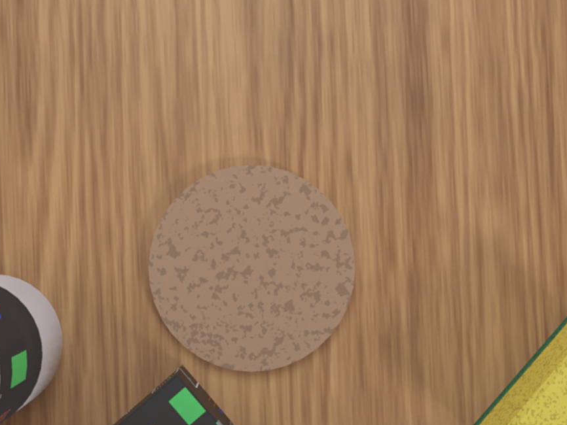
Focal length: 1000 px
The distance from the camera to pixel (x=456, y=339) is 17.3 inches.
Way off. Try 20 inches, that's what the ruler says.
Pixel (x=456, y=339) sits 20 inches from the camera.
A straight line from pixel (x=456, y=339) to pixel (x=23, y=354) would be 8.5 inches long.
